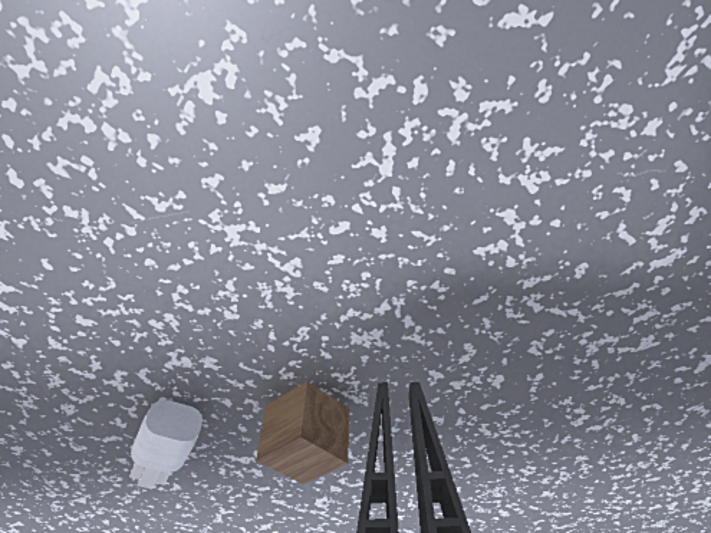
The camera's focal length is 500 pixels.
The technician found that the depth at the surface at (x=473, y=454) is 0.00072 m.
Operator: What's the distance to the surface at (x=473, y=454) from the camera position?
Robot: 0.00072 m can't be right. It looks like about 0.172 m.
